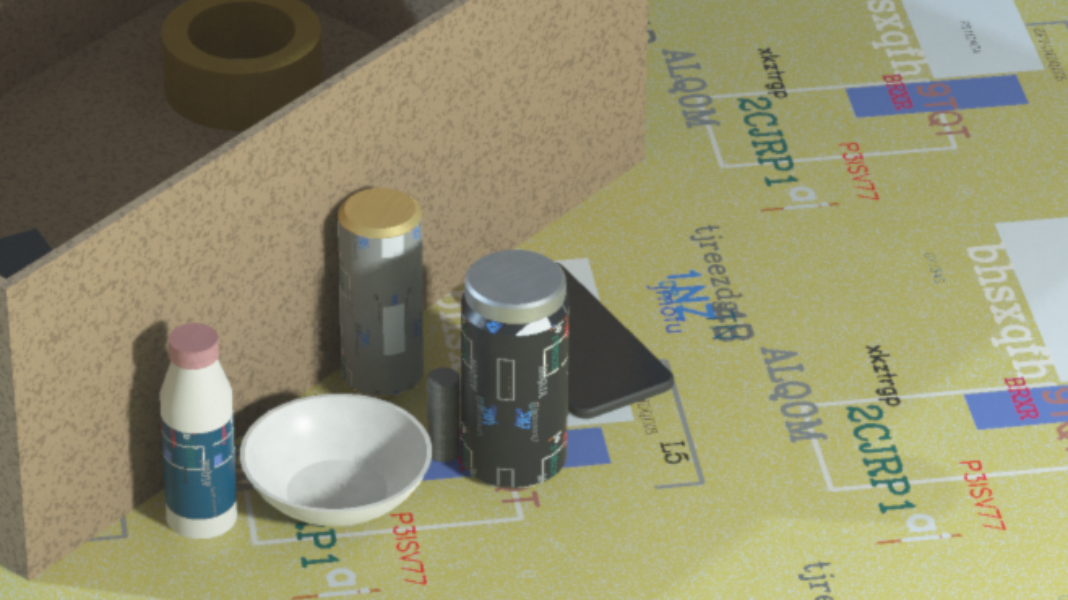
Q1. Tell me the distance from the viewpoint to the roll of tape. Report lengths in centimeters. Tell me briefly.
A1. Around 314 centimeters.

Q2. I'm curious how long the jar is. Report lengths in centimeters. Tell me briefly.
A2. 15 centimeters end to end.

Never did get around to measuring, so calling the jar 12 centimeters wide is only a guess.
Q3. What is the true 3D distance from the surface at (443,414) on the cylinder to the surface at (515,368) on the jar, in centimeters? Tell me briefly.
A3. Around 8 centimeters.

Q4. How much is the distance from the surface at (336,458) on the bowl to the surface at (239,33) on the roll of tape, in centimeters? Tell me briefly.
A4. About 47 centimeters, straight-line.

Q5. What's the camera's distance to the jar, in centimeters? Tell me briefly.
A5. Somewhere near 270 centimeters.

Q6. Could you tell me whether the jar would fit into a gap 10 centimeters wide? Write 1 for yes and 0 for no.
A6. 1

